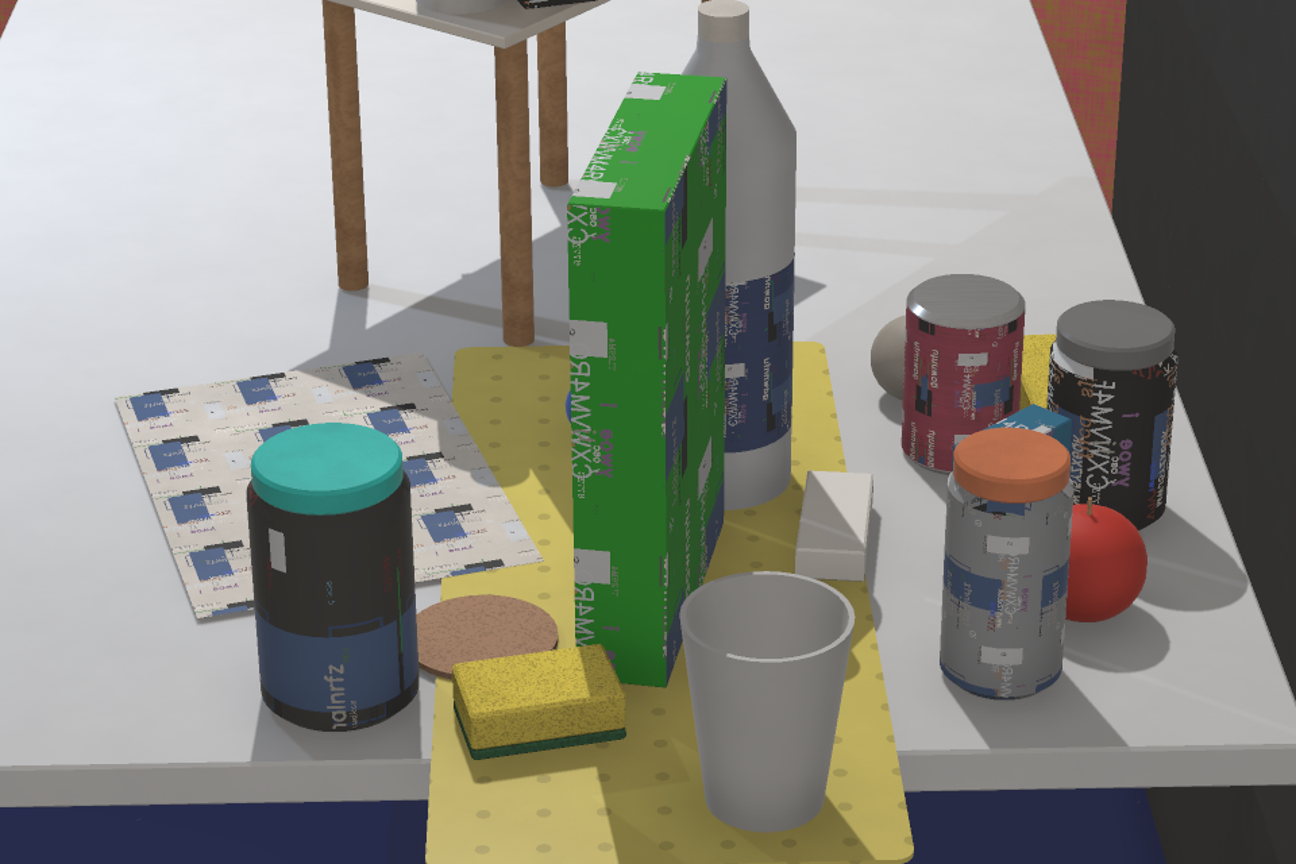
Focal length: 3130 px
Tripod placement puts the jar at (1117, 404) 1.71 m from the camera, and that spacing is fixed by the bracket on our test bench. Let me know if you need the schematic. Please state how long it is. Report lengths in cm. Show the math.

Distance from the camera = 171.0 cm (from the question)
Endpoints: (1101, 505), (1118, 300)
Size in the image = √((1118 - 1101)² + (505 - 300)²) = 206 px
Real size = distance from the camera · size in the image / focal length = 171.0 · 206 / 3130 = 11.3 cm
